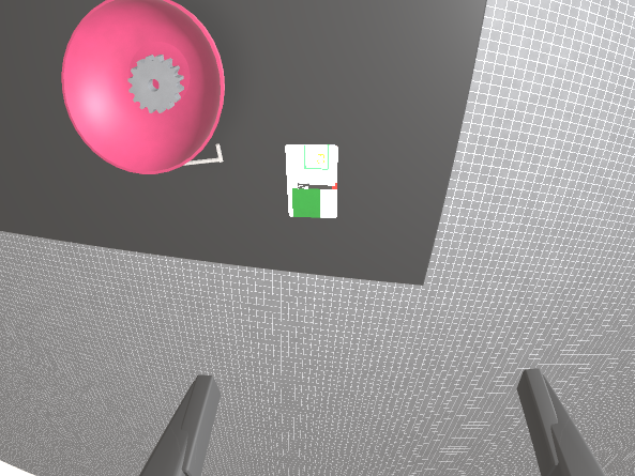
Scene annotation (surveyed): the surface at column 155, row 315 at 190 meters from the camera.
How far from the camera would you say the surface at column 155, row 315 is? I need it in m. 190 meters can't be right. It looks like about 1.962 meters.
